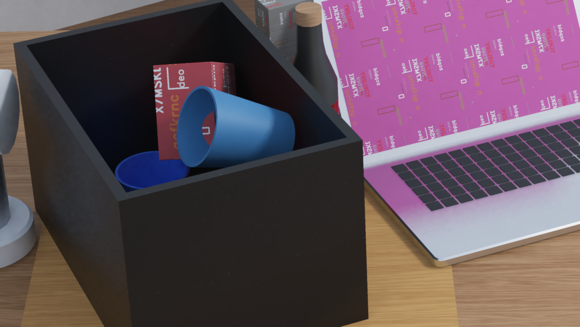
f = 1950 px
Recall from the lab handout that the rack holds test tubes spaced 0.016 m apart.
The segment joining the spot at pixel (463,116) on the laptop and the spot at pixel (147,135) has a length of 0.39 m.
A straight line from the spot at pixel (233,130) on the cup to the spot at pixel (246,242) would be 0.13 m long.
